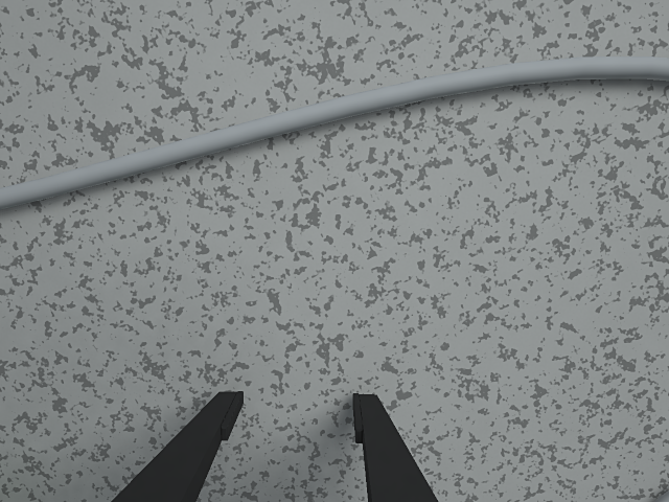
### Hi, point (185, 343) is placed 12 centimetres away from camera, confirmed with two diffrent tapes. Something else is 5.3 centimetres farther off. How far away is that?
It works out to 17.3 centimetres.

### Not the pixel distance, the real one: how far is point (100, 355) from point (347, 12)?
I get 10.3 centimetres.

